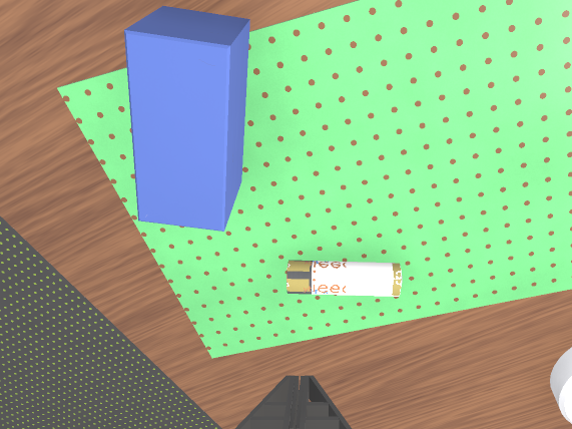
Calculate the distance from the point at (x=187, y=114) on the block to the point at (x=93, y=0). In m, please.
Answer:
0.086 meters
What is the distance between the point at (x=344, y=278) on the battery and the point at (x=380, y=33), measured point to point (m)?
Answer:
0.141 meters
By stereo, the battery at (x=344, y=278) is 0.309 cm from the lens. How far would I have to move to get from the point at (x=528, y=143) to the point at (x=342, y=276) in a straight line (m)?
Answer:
0.131 meters
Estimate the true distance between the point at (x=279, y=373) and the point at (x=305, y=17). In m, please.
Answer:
0.256 meters
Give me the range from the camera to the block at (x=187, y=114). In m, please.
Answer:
0.225 meters
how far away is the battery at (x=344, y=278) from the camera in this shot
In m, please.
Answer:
Roughly 0.309 meters. The 0.309 cm figure must have the wrong number or unit.
